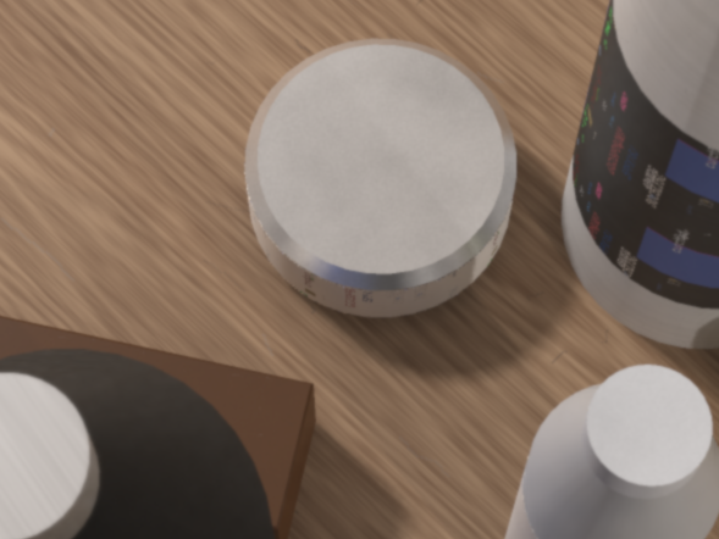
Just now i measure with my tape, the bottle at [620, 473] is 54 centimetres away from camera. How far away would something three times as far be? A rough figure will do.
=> 162 centimetres.
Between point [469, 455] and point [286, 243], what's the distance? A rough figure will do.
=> 9 centimetres.
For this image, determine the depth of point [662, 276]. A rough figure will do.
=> 67 centimetres.
